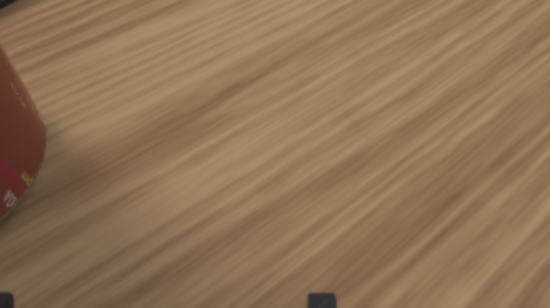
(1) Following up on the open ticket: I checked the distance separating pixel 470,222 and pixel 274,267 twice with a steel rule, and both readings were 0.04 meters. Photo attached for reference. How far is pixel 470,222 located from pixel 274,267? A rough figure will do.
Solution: 0.04 meters
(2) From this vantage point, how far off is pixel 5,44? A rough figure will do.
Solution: 0.14 meters
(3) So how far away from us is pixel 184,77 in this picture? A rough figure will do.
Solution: 0.13 meters
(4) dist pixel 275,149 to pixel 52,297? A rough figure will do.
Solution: 0.05 meters
